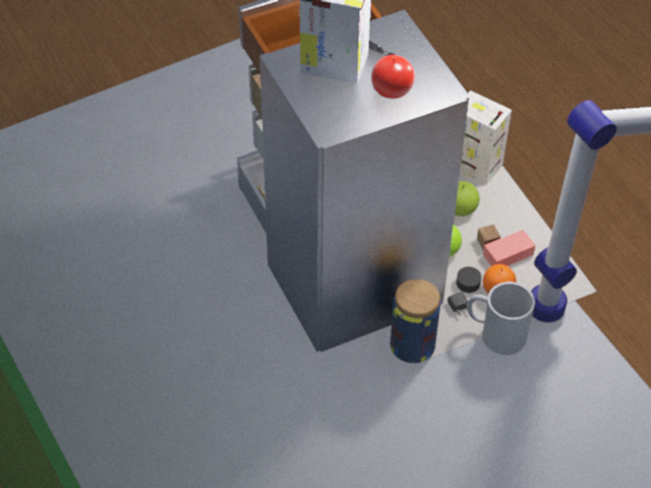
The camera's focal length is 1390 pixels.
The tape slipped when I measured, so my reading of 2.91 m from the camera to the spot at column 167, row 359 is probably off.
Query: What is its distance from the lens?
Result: approximately 2.51 m
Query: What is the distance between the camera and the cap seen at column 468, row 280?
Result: approximately 2.6 m
